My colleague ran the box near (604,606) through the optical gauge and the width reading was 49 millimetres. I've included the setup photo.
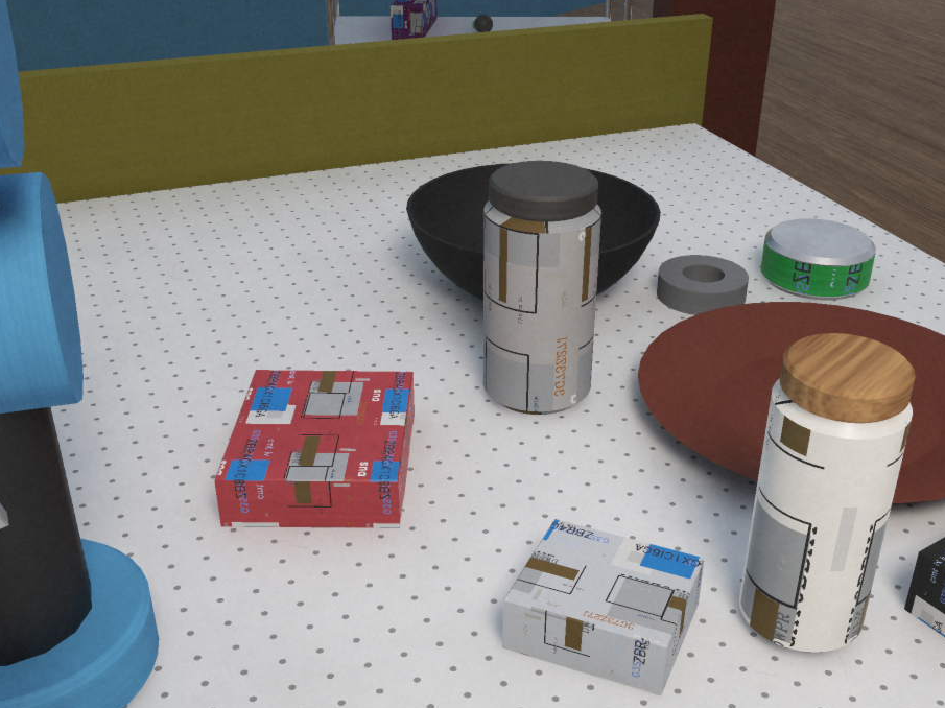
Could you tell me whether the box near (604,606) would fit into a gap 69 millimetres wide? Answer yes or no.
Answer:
yes
